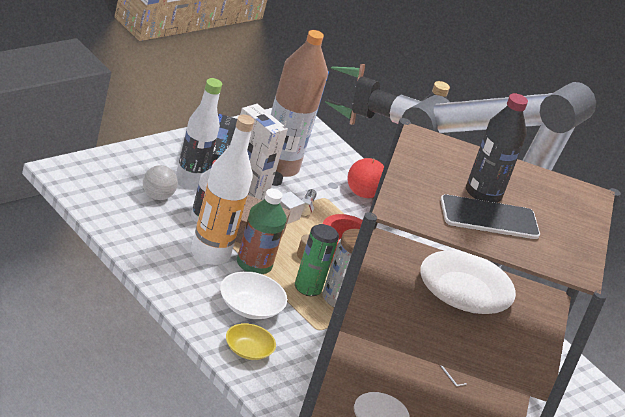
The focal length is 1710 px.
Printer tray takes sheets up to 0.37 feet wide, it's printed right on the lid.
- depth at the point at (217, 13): 18 feet
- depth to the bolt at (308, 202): 11 feet
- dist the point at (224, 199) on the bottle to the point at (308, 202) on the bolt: 1 foot
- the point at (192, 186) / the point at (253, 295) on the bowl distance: 1 foot
